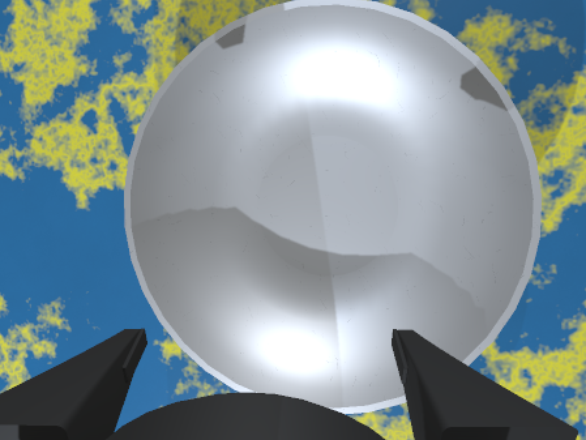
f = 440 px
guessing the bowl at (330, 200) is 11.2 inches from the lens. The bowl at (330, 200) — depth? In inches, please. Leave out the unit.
8.6
